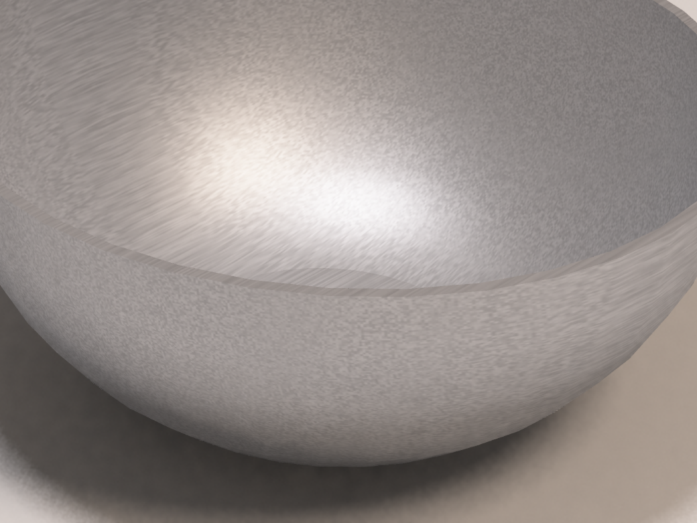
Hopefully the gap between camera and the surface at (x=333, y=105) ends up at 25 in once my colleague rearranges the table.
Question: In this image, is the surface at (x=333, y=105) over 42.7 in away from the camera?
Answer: no

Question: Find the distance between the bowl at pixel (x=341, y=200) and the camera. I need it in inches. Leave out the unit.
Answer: 28.6

